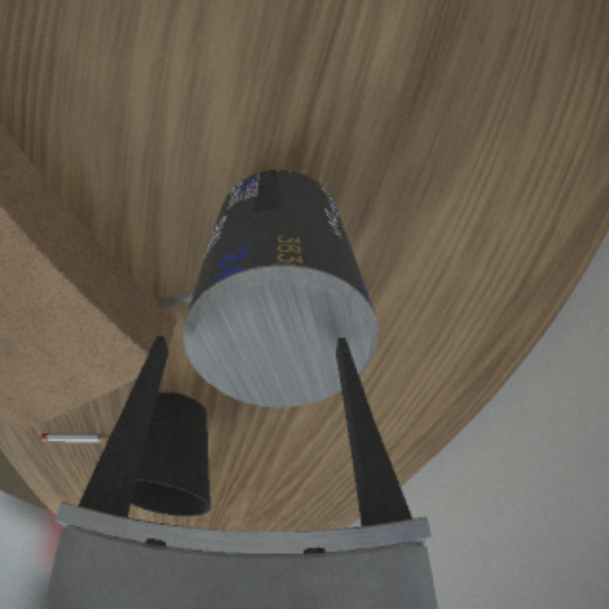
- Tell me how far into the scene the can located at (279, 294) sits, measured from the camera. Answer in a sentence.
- The depth of the can located at (279, 294) is 114 mm.
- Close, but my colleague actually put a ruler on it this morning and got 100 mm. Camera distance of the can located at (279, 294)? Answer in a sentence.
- The distance between the lens and the can located at (279, 294) is 100 mm.
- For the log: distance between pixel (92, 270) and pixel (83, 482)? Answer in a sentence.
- The segment joining pixel (92, 270) and pixel (83, 482) has a length of 439 mm.
